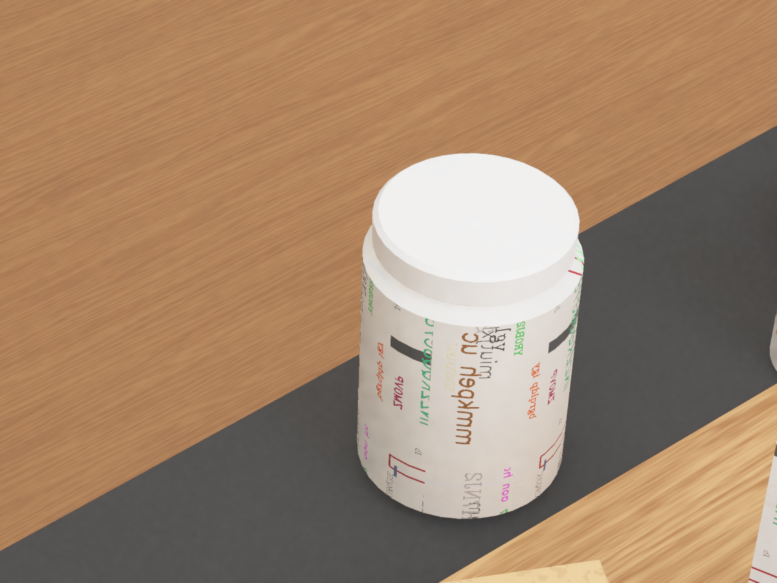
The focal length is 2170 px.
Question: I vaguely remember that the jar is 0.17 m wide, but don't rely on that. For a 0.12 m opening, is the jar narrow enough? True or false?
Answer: True.

